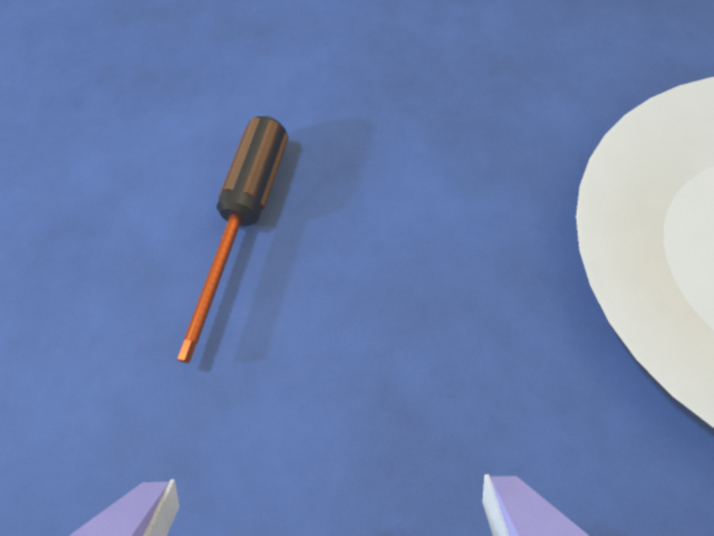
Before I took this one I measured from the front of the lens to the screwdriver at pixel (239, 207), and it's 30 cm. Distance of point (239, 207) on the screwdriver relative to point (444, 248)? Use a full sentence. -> As the crow flies, point (239, 207) on the screwdriver to point (444, 248) is 12.7 cm.
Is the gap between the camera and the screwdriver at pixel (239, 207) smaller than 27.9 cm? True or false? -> False
